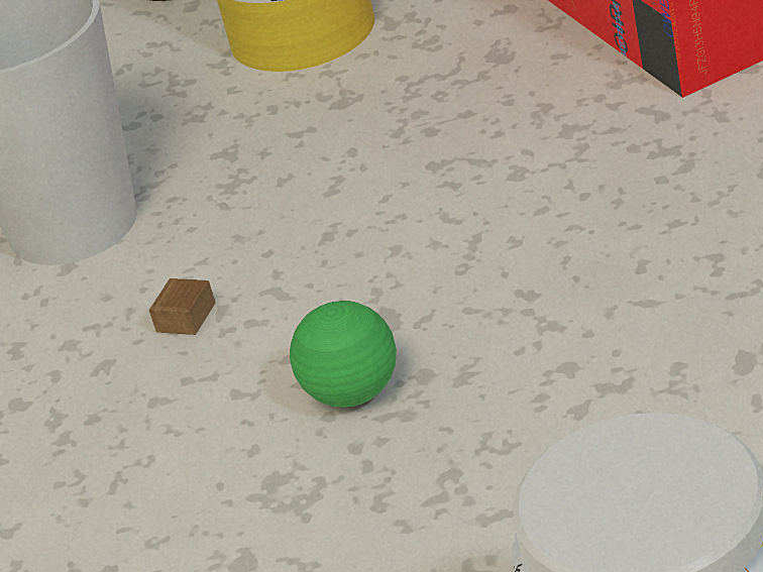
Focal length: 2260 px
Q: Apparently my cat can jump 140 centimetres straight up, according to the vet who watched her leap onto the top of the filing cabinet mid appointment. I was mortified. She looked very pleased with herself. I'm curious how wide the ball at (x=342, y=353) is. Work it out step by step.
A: Distance ≈ 89.9 cm
Edge pixels: (290, 354), (396, 354)
Span in the image = 396 − 290 = 106 px
Physical span = distance × span in the image ÷ focal length = 89.9 × 106 ÷ 2260 = 4.2 cm
